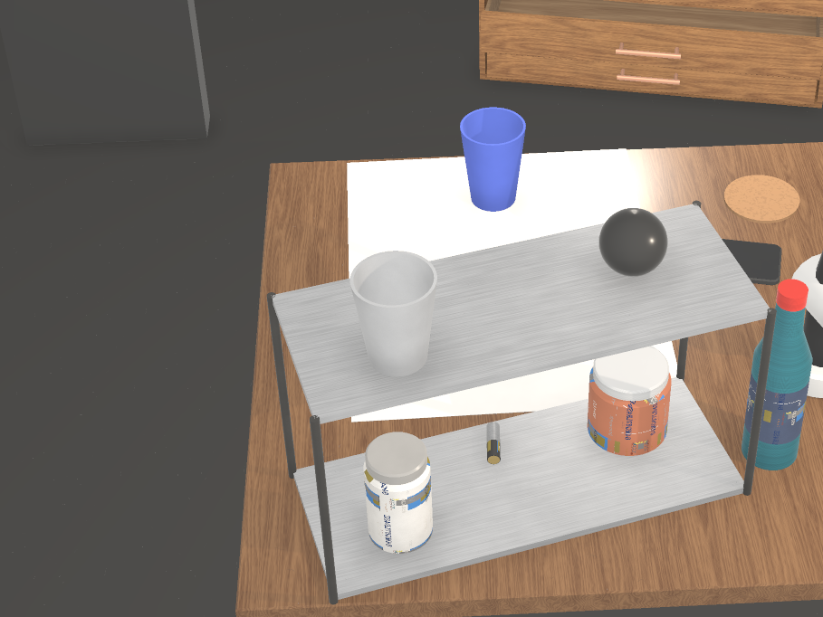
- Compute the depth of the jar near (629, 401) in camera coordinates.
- About 1.7 m from the camera.
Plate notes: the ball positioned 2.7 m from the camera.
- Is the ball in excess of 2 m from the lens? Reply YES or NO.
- YES
